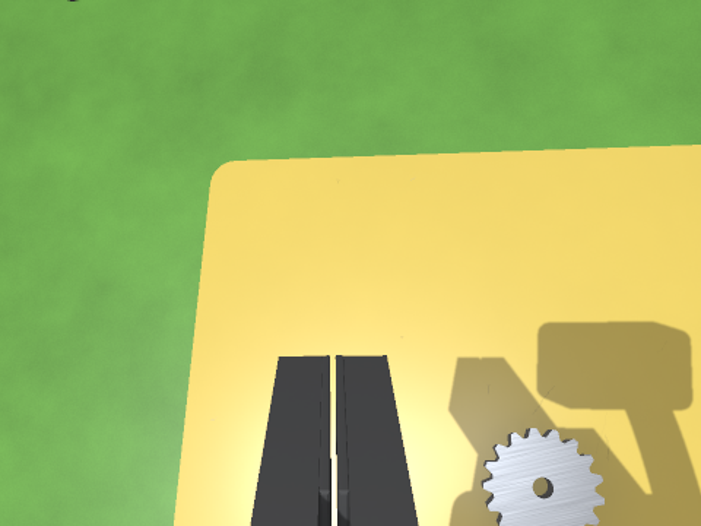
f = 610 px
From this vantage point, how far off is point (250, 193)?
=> 0.303m
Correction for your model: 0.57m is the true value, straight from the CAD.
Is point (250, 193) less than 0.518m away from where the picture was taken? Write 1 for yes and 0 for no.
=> 0
